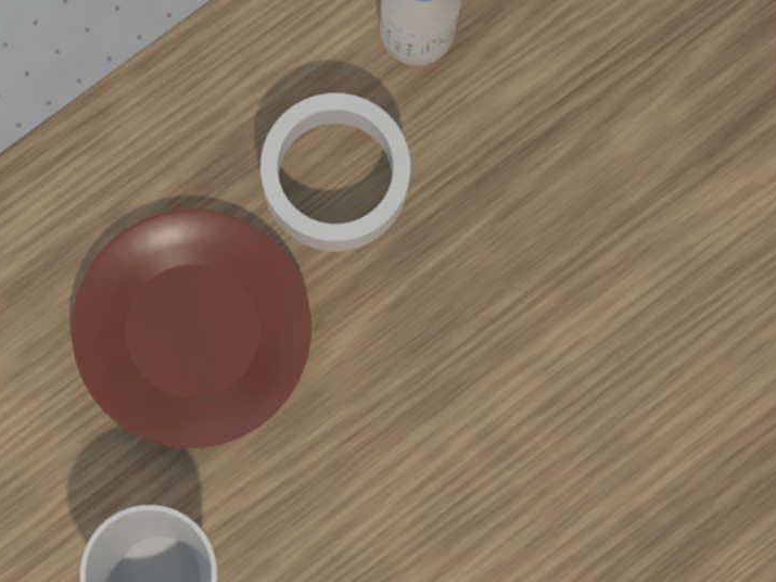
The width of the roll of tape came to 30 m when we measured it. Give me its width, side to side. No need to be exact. I think there's been a mix-up: it looks like 0.1 m, not 30 m.
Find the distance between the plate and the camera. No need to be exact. 1.7 m.
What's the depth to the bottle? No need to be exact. 1.6 m.
